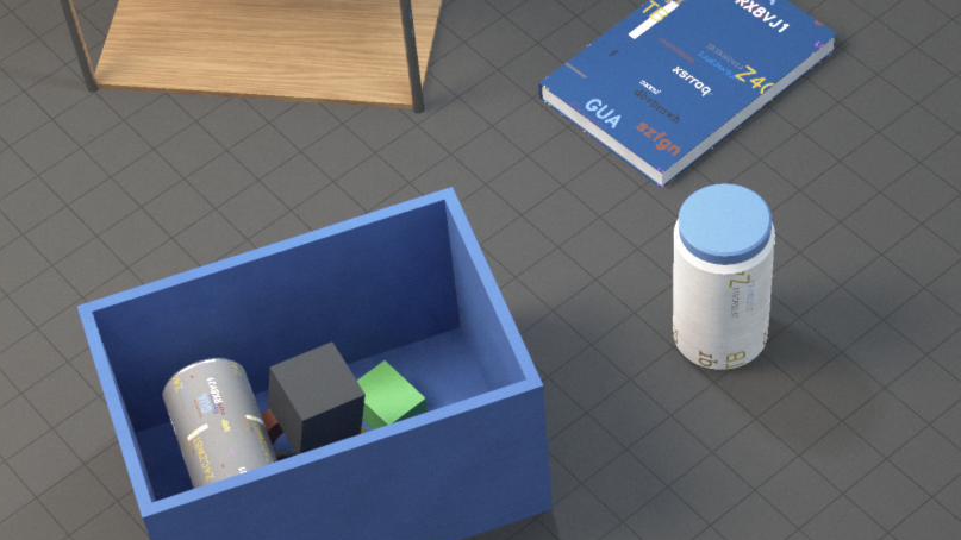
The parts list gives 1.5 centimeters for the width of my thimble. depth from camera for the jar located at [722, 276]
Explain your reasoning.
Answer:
Physical span ≈ 7.3 cm
Opposite edges: (674, 276), (771, 278)
Apparent span = √((771 - 674)² + (278 - 276)²) = 97 px
Focal length ≈ 2190 px
Depth = focal length · physical span / apparent span = 2190 · 7.3 / 97 = 164.8 cm
